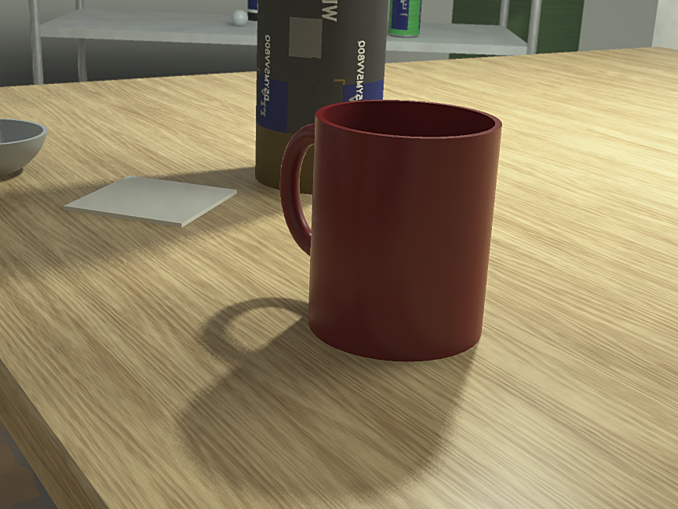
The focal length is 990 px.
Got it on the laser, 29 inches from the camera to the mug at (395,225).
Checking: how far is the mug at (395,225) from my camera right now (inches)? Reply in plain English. The mug at (395,225) is at a depth of 29 inches.
